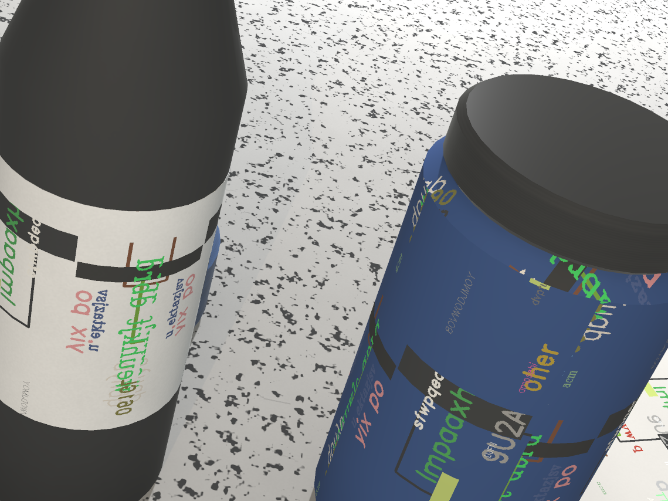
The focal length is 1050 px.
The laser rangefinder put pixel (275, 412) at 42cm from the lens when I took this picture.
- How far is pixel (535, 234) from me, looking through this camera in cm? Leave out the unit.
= 27.7
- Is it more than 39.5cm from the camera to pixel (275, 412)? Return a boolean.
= true
